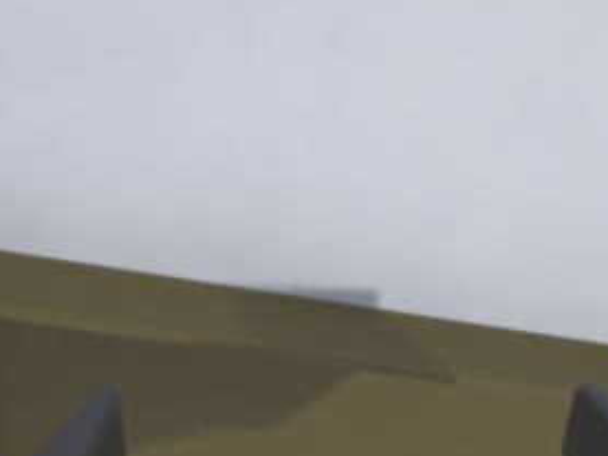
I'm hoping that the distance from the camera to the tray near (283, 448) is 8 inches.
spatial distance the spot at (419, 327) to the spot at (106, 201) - 2.9 inches
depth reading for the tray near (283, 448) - 6.7 inches
